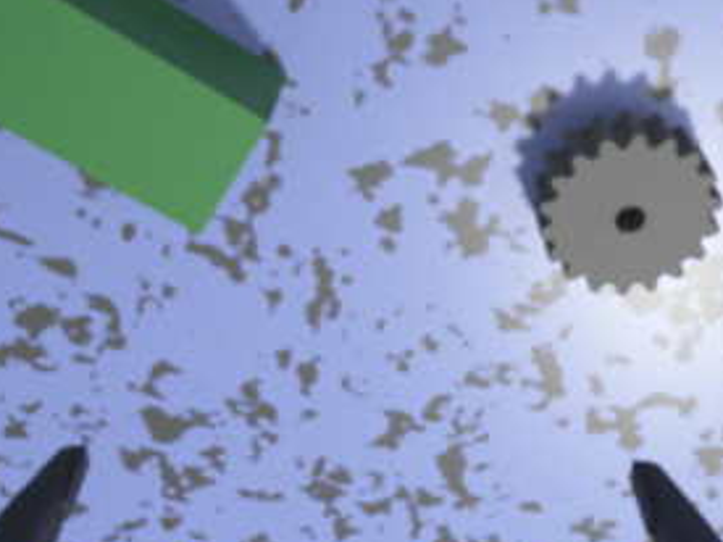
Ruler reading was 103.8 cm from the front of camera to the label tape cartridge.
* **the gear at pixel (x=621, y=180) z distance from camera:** 24.4 cm.
